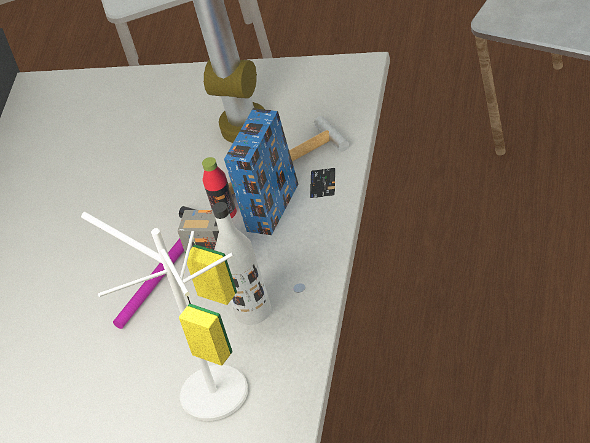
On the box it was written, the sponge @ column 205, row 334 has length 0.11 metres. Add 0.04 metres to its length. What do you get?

0.15 metres

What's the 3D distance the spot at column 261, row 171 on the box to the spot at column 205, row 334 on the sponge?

0.65 metres

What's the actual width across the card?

0.05 metres

